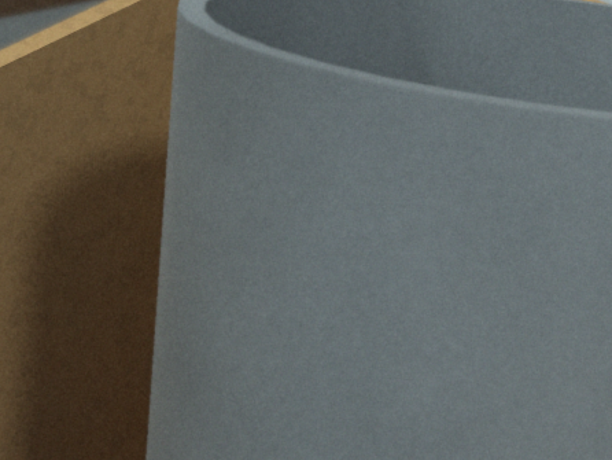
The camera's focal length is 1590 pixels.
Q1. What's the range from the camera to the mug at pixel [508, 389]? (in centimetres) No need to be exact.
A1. about 15 centimetres

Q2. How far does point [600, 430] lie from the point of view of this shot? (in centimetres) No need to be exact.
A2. about 15 centimetres

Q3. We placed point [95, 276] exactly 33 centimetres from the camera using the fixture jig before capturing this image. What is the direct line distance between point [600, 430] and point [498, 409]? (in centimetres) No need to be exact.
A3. about 1 centimetre

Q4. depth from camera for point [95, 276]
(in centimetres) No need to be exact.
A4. 33 centimetres

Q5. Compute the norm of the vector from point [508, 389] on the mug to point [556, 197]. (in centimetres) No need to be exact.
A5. about 2 centimetres

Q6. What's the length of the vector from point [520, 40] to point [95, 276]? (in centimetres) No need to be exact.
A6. about 12 centimetres

